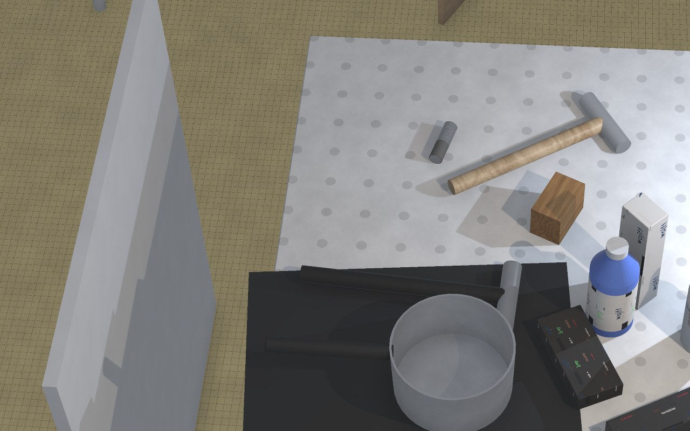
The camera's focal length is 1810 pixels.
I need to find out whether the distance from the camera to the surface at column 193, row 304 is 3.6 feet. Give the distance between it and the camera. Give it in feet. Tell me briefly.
It's 11 feet away.

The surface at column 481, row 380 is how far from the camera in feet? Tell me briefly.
8.2 feet.

